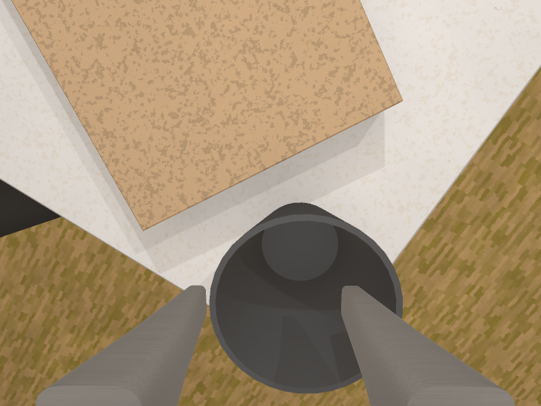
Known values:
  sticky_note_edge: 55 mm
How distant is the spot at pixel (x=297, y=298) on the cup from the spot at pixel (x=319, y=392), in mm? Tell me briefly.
Around 78 mm, point to point.
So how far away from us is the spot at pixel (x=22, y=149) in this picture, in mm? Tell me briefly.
Depth: 263 mm.
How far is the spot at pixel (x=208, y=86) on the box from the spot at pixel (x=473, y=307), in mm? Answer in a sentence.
That's roughly 978 mm.
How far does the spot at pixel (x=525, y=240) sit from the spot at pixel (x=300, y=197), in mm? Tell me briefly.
Looks like 884 mm.
